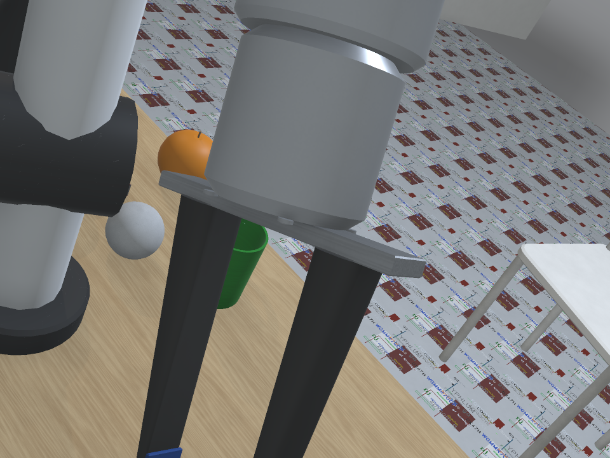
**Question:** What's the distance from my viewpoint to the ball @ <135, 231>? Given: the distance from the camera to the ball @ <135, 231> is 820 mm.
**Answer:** 820 mm.

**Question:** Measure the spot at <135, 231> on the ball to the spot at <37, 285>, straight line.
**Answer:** Roughly 154 mm.

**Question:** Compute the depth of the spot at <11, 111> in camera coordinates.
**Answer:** Roughly 573 mm.

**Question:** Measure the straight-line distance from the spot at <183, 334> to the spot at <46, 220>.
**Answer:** Roughly 417 mm.

